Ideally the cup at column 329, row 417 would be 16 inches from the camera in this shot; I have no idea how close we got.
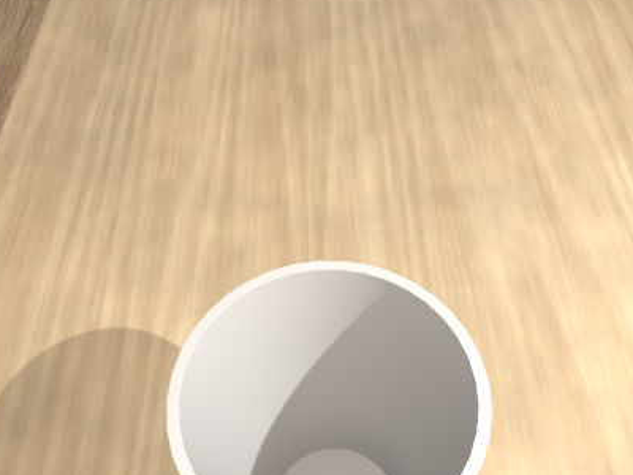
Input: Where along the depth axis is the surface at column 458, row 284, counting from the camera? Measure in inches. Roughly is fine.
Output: 12 inches
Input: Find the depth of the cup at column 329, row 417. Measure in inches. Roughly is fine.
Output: 9 inches
